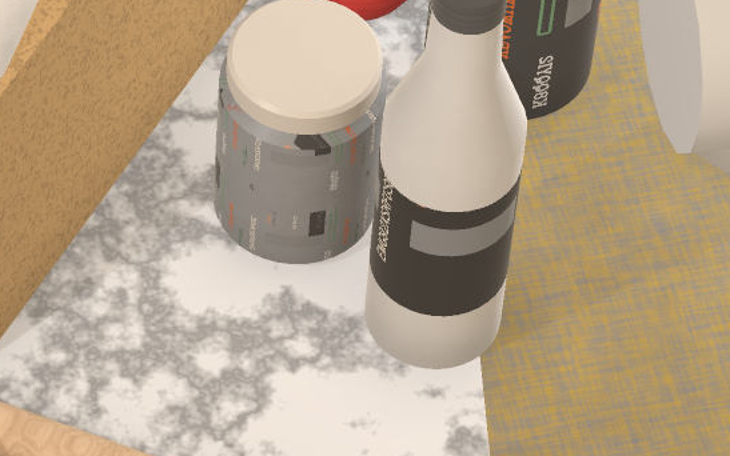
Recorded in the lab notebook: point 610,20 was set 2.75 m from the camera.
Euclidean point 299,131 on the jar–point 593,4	0.22 m
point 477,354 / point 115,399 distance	0.21 m
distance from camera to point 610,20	2.75 m
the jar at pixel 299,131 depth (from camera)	2.53 m
